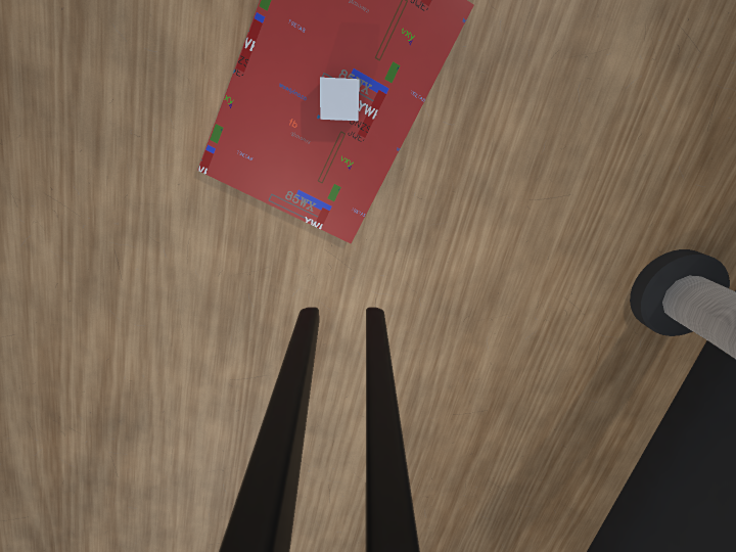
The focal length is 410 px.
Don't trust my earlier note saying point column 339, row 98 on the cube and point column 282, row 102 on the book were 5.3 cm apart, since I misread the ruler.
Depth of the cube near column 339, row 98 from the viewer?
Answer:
31.2 cm from the camera.
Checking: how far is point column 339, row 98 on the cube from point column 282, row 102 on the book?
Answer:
I'd say 5.6 cm.
